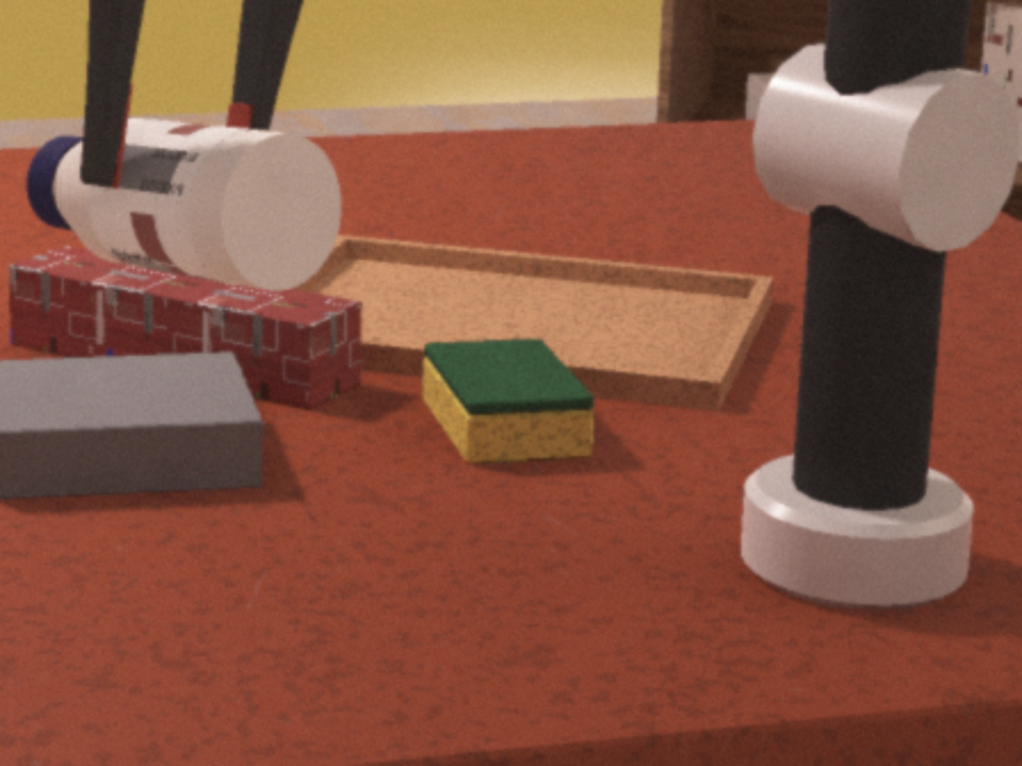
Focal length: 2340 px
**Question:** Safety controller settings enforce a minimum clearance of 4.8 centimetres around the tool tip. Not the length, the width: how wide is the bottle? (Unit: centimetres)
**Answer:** 4.4

